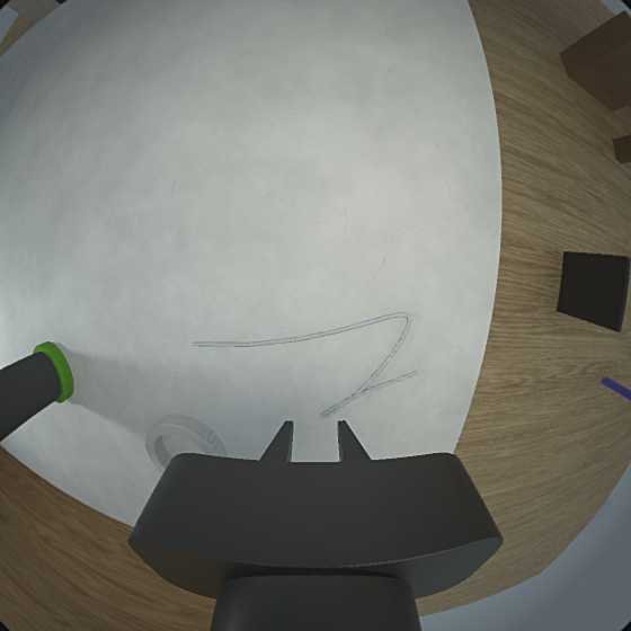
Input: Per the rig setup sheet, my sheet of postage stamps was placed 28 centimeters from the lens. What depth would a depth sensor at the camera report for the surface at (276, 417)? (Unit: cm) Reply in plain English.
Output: It's roughly 27 centimeters from the lens.
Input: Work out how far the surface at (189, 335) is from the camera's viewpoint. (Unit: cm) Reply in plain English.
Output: Around 25 centimeters.
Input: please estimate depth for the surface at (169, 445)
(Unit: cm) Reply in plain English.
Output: That's 28 centimeters.
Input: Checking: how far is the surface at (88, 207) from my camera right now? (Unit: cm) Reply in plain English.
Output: Maybe 22 centimeters.
